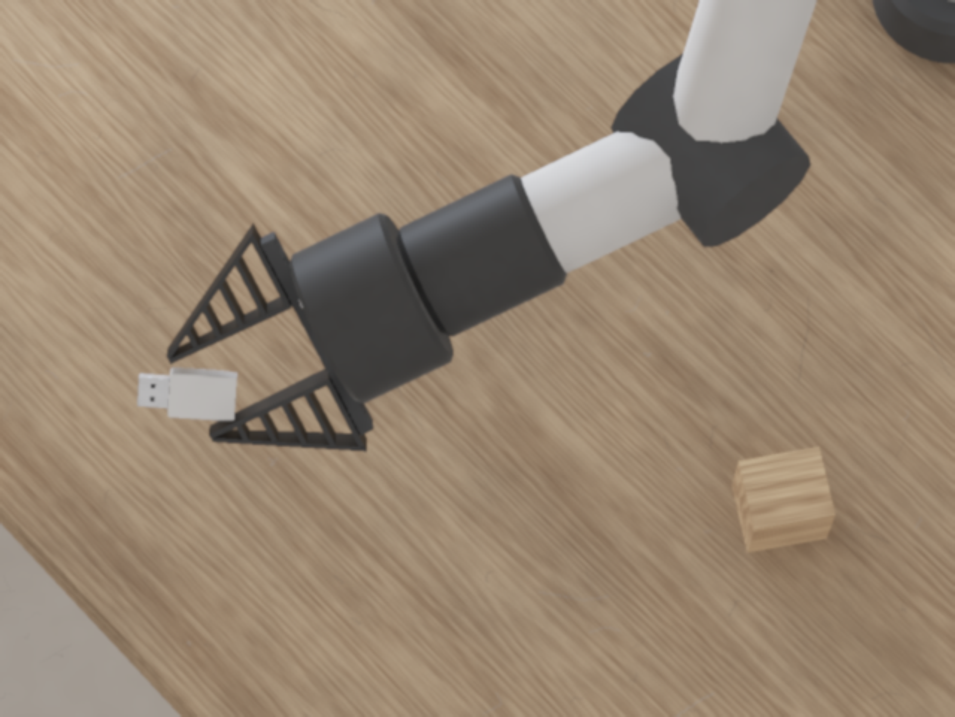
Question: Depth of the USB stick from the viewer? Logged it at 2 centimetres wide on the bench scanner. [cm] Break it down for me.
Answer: Physical size = 2.0 cm (as stated)
Edges: (185, 416), (188, 367)
Size in pixels = √((188 - 185)² + (416 - 367)²) = 49 px
Focal length ≈ 3130 px
Distance = focal length × physical size / size in pixels = 3130 × 2.0 / 49 = 127.8 cm
